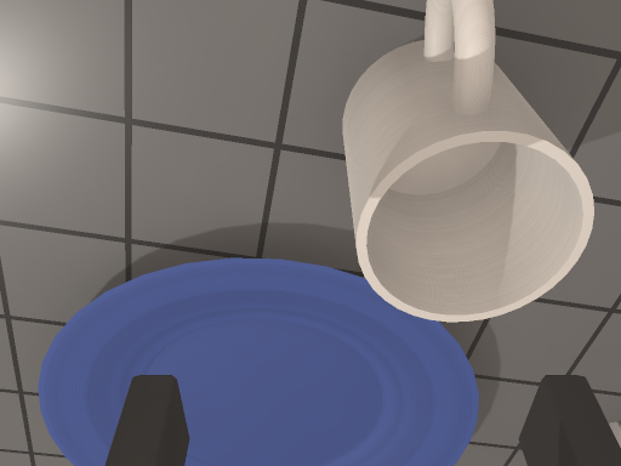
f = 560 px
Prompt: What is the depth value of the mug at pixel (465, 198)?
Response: 225 mm.

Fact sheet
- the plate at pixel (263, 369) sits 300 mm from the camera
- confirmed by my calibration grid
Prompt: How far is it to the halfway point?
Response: 150 mm.

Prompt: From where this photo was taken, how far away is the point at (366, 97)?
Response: 193 mm.

